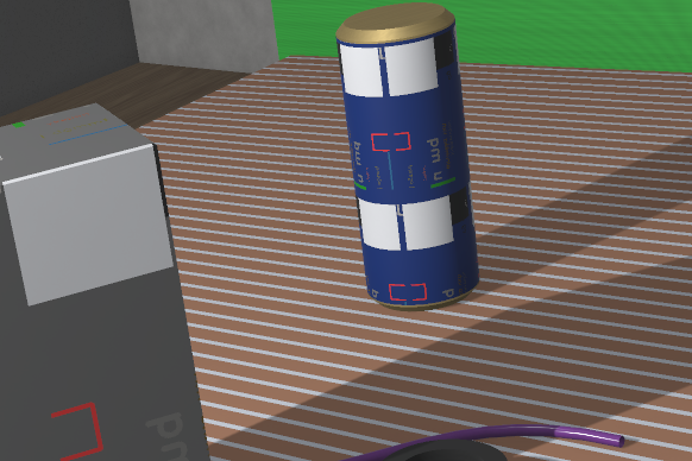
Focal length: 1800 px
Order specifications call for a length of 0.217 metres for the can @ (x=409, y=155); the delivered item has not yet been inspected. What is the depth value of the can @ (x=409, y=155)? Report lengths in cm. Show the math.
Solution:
Actual span ≈ 13.9 cm
Endpoints: (393, 5), (426, 309)
Span in the image = sqrt((426 - 393)^2 + (309 - 5)^2) = 306 px
Distance = focal length * actual span / span in the image = 1800 * 13.9 / 306 = 81.8 cm
